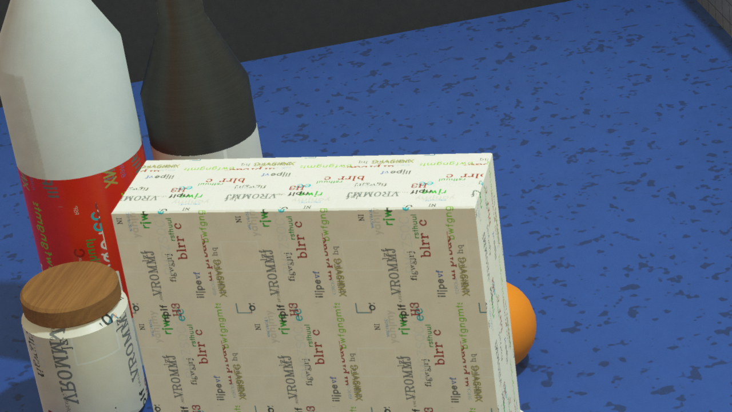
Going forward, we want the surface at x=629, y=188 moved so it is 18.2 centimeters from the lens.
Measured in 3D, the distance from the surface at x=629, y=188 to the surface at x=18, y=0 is 51.5 centimeters.
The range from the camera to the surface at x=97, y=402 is 126.9 centimeters.
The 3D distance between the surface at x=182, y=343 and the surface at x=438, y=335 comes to 13.1 centimeters.
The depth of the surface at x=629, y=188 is 149.9 centimeters.
